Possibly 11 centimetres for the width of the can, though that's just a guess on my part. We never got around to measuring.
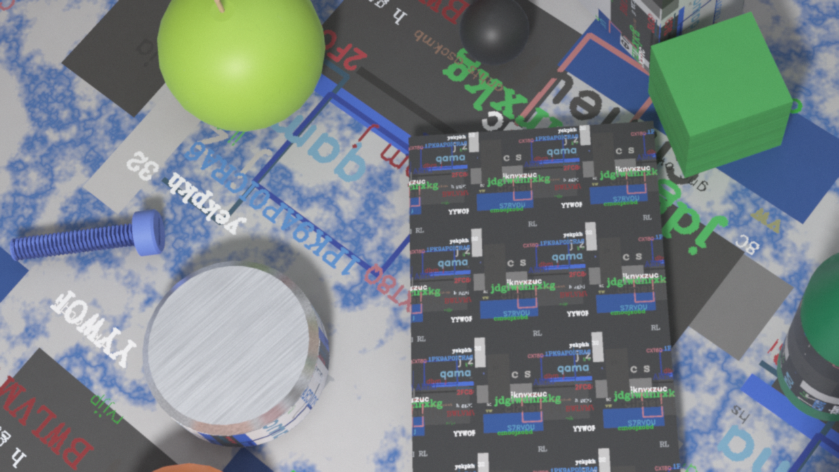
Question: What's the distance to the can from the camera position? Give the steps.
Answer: True size ≈ 8.8 cm
Edge pixels: (171, 288), (302, 419)
Apparent size = √((302 - 171)² + (419 - 288)²) = 185 px
Focal length ≈ 1420 px
Depth = focal length × true size / apparent size = 1420 × 8.8 / 185 = 67.5 cm
